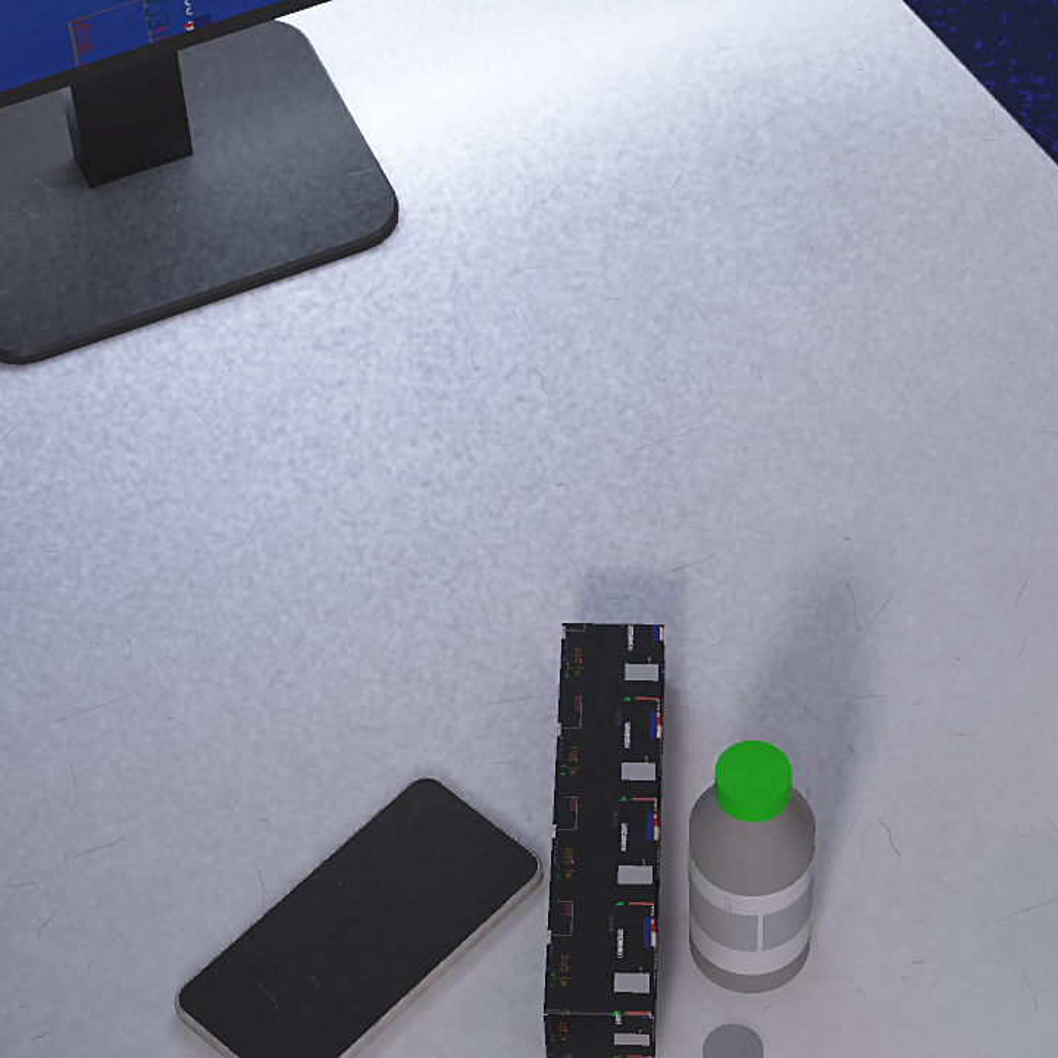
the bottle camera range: 140 cm
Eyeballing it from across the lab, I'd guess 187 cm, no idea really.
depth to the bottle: 140 cm
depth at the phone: 150 cm
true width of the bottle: 5 cm
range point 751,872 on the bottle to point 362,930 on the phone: 18 cm
